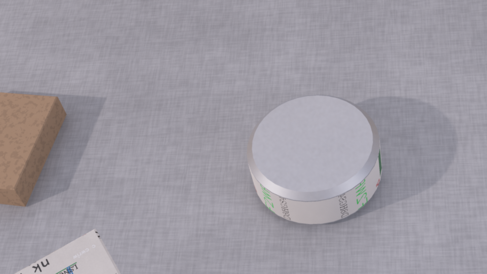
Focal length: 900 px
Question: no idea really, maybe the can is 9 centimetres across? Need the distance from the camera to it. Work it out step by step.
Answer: Real size ~ 8.2 cm
Edges: (251, 172), (380, 146)
Apparent size = sqrt((380 - 251)**2 + (172 - 146)**2) = 132 px
Depth = focal length * real size / apparent size = 900 * 8.2 / 132 = 55.9 cm
